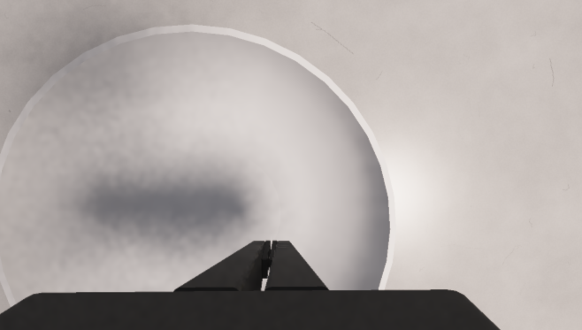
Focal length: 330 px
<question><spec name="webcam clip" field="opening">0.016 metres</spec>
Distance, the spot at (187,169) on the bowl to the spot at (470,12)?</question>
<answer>0.197 metres</answer>
